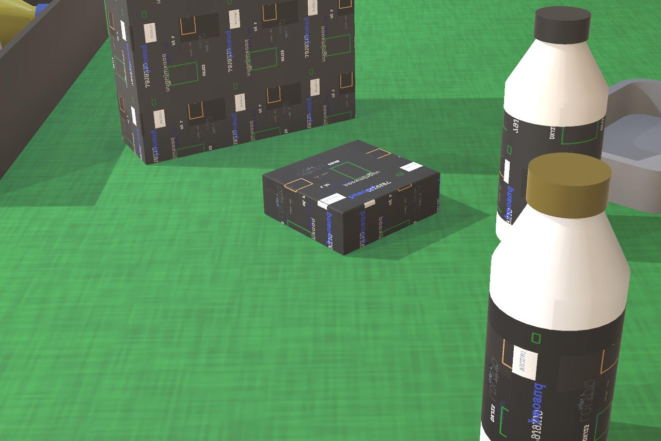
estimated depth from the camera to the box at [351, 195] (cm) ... 57.9
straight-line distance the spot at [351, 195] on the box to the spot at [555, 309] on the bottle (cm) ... 24
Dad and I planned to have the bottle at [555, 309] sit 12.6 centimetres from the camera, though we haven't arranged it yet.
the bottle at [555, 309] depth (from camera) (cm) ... 35.4
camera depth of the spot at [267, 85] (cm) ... 71.8
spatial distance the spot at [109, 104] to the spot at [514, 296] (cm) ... 53.1
